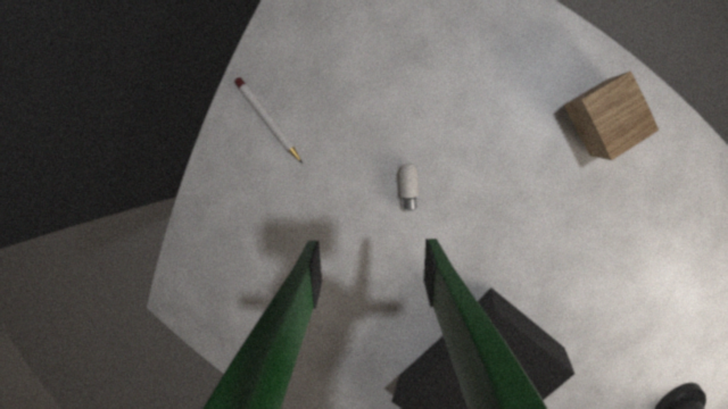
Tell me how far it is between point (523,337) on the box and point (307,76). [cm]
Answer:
around 34.7cm
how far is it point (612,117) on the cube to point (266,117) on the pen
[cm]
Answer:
around 34.4cm
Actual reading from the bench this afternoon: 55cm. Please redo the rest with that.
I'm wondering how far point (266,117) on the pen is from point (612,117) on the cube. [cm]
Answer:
55cm
